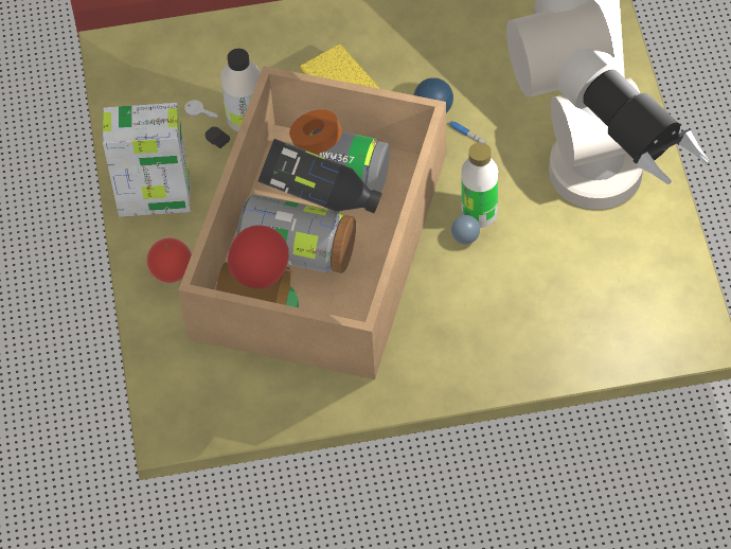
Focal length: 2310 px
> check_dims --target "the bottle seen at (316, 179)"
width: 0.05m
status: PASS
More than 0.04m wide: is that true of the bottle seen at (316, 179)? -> Yes.
